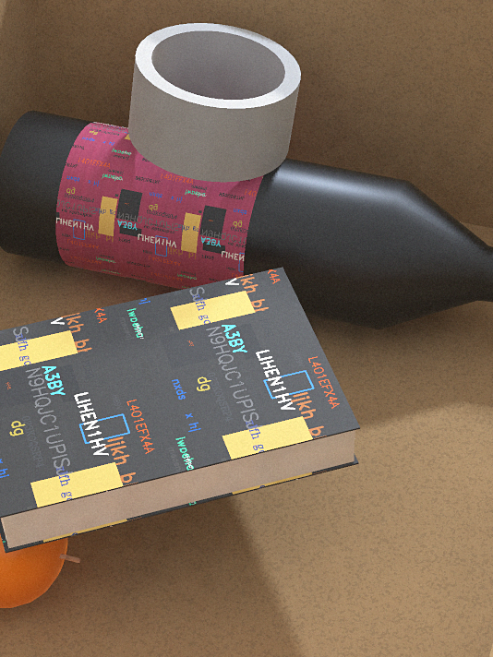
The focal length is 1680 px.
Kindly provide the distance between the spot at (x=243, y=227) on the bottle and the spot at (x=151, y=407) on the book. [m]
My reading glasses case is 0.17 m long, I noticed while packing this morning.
about 0.17 m
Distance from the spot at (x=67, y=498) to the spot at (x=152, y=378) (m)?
about 0.08 m
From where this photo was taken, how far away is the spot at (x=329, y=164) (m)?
about 1.07 m
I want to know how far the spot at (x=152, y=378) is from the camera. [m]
about 0.83 m
